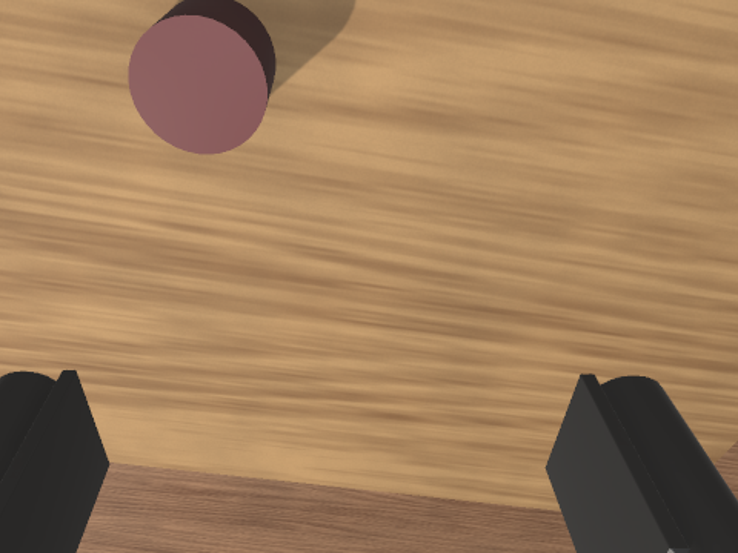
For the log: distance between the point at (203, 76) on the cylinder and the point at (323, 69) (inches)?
1.6 in
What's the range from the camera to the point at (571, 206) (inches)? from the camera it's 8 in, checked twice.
8 in
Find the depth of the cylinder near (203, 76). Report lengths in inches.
5.5 in
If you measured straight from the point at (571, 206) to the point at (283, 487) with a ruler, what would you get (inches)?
8.2 in
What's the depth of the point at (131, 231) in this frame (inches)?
7.8 in
